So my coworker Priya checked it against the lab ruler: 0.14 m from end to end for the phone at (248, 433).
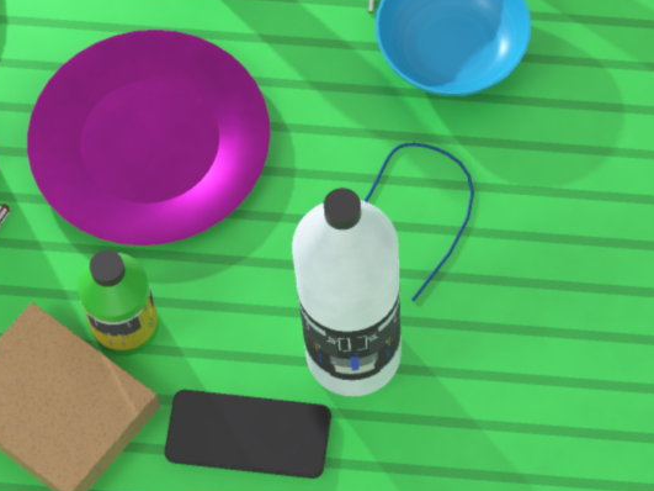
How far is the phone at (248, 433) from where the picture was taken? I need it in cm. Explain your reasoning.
Real span: about 14.0 cm (given)
Opposite edges: (168, 425), (326, 442)
Apparent span = sqrt((326 - 168)^2 + (442 - 425)^2) = 159 px
Focal length: about 2190 px
Distance from the camera = focal length * real span / apparent span = 2190 * 14.0 / 159 = 192.8 cm
